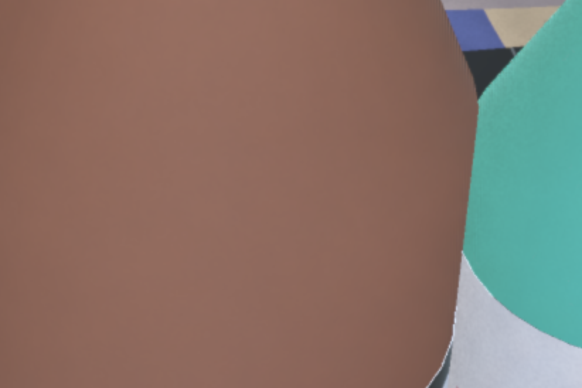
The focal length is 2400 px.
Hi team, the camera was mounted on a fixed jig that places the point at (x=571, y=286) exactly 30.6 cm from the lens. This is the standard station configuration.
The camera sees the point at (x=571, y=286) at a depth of 30.6 cm.
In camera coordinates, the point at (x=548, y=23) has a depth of 31.4 cm.
